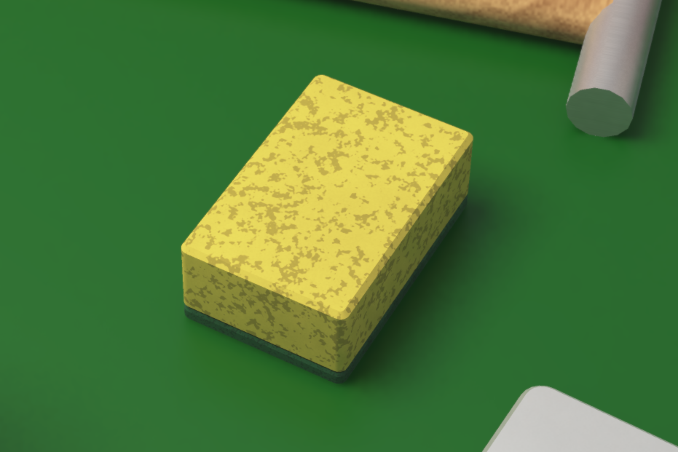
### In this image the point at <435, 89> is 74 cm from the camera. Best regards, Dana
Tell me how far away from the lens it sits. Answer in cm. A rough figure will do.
Based on your figure, 74 cm.

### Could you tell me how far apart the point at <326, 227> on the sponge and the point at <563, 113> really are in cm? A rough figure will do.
Straight line: 12 cm.

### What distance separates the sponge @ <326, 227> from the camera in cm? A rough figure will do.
65 cm from the camera.

